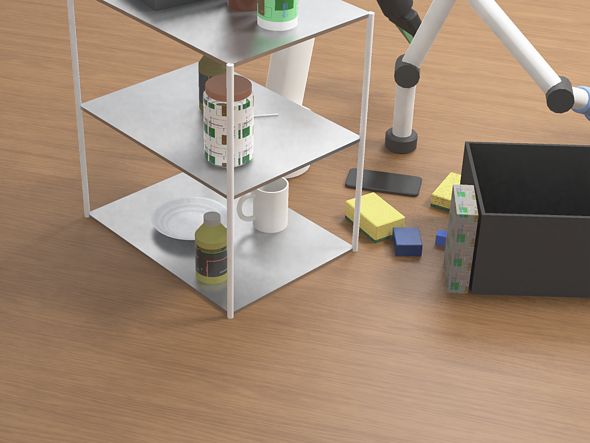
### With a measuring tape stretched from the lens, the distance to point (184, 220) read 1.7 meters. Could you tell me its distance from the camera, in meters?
1.7 meters

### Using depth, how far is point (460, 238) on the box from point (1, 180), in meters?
Approximately 0.72 meters

